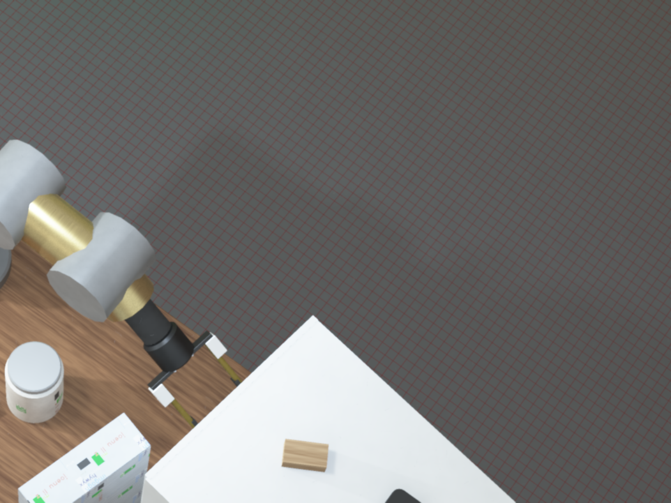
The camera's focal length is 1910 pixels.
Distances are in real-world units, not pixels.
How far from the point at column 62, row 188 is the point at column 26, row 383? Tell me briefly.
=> ~0.32 metres
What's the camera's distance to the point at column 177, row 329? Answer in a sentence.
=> The point at column 177, row 329 sits about 2.74 metres away.
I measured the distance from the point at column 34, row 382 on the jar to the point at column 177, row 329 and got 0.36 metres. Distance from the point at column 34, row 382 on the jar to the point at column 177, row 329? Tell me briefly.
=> 0.36 metres
